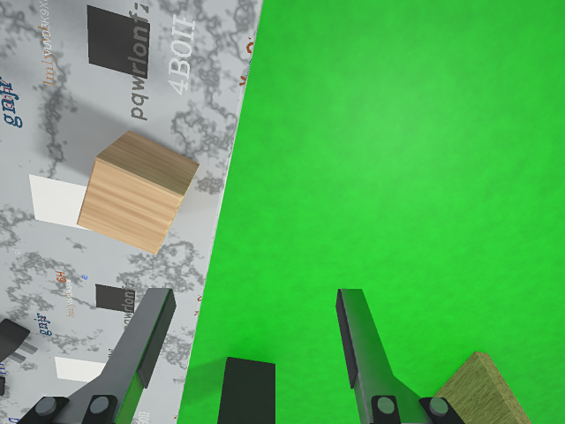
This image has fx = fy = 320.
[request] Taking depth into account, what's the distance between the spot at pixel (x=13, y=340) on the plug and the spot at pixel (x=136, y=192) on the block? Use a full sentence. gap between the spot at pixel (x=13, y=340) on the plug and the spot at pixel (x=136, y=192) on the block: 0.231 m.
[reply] The 3D distance between the spot at pixel (x=13, y=340) on the plug and the spot at pixel (x=136, y=192) on the block comes to 0.231 m.
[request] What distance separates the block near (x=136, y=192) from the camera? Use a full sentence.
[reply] Measured from the camera, the block near (x=136, y=192) is 0.178 m away.
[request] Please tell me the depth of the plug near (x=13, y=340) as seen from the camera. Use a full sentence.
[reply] The camera is separated from the plug near (x=13, y=340) by 0.288 m.
